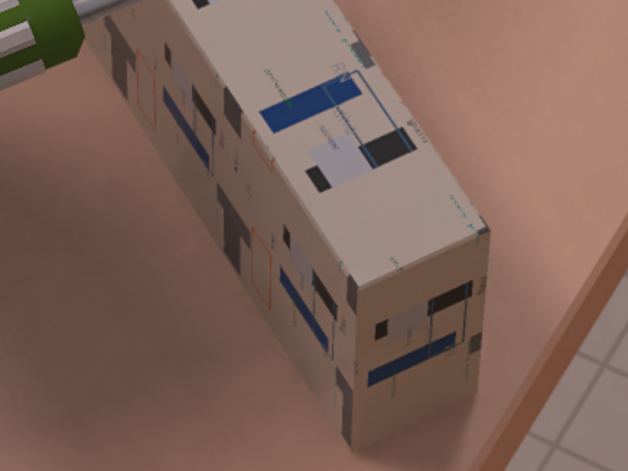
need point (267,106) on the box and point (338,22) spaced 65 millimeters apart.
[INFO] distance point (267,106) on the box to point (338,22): 32 millimeters
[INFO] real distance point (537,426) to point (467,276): 894 millimeters
